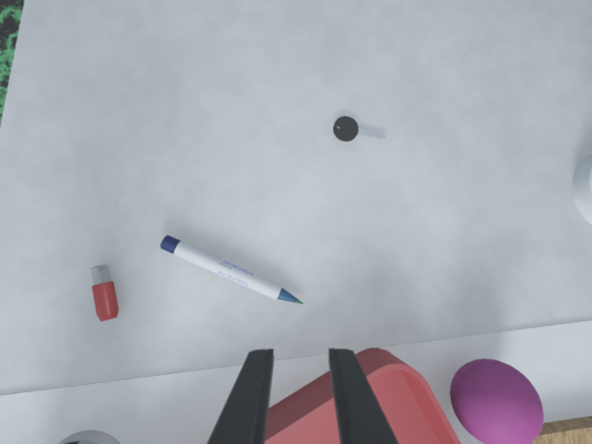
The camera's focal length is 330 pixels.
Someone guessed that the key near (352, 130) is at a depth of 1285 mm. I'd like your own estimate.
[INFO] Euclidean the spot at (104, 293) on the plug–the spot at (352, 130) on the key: 268 mm
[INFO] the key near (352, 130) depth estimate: 324 mm
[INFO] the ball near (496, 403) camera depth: 246 mm
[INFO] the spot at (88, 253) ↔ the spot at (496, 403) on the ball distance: 353 mm
